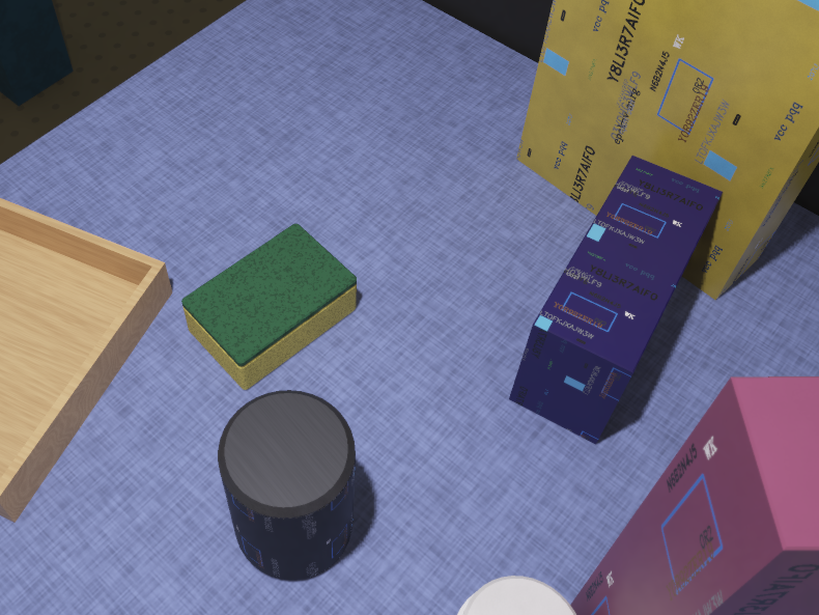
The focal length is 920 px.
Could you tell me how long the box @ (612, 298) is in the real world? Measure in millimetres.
186 millimeters end to end.
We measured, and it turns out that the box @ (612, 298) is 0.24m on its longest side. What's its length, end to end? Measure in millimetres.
It's 240 millimeters long.
